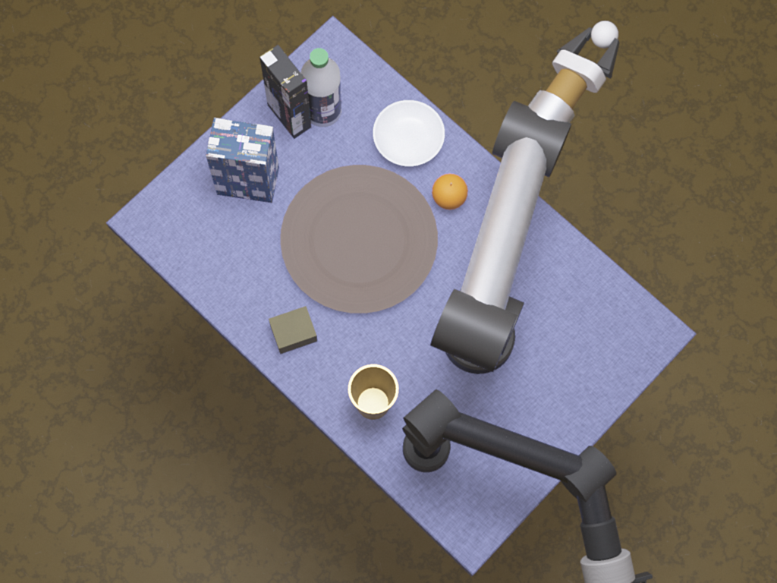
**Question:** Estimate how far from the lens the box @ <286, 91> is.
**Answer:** roughly 222 centimetres

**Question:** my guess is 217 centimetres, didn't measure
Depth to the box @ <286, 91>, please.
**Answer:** roughly 222 centimetres

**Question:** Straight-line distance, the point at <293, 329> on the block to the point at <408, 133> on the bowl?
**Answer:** roughly 42 centimetres

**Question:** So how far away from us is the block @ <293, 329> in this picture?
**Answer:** roughly 225 centimetres

